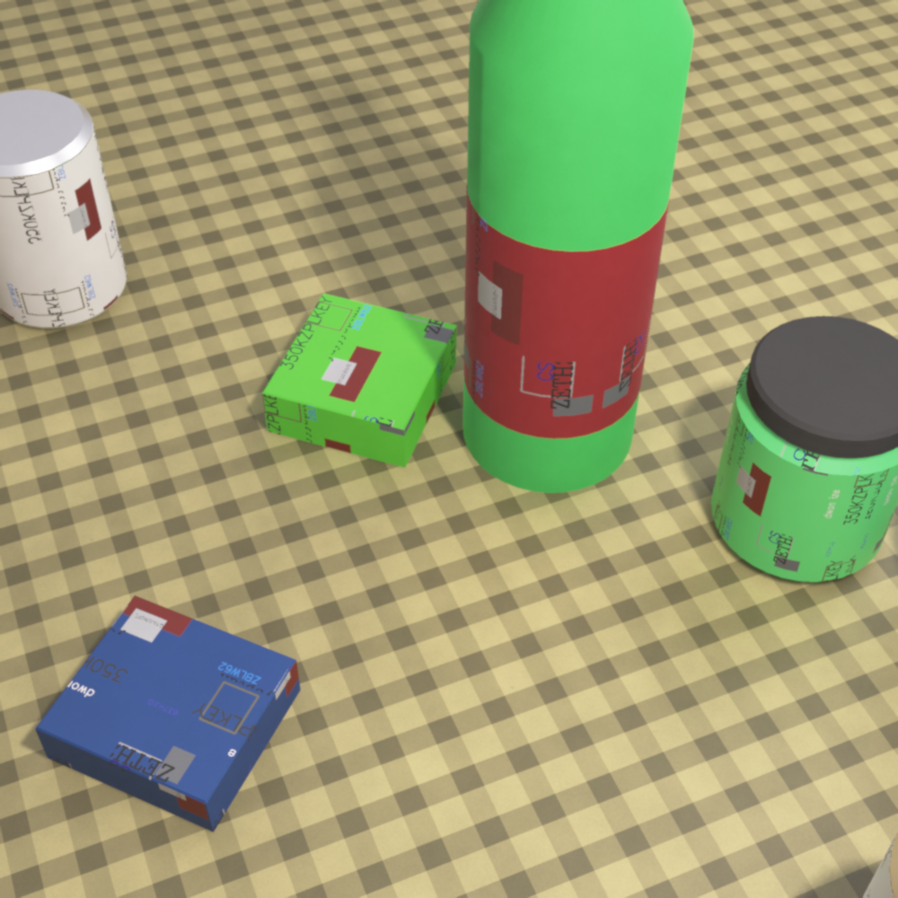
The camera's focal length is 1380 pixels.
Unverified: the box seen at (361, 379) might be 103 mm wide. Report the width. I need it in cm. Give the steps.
Distance from the camera ~ 71.0 cm
Edges: (284, 357), (438, 398)
Apparent size = sqrt((438 - 284)**2 + (398 - 357)**2) = 159 px
Actual size = distance from the camera * apparent size / focal length = 71.0 * 159 / 1380 = 8.2 cm
